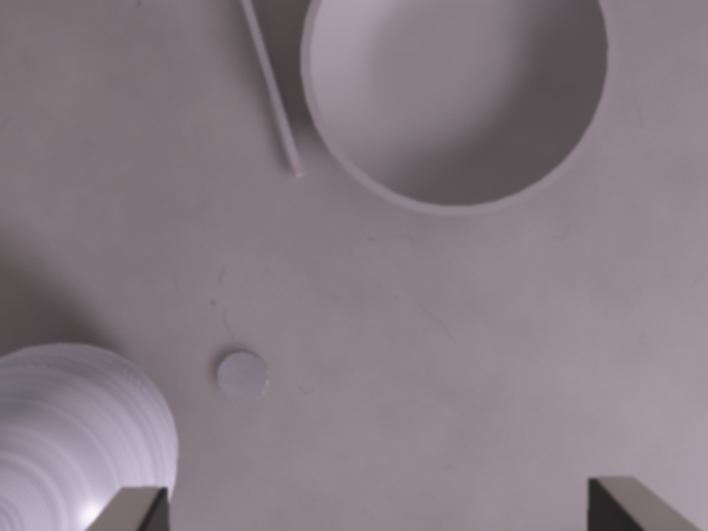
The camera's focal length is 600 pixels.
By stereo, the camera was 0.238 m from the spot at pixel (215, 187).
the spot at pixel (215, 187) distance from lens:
0.238 m
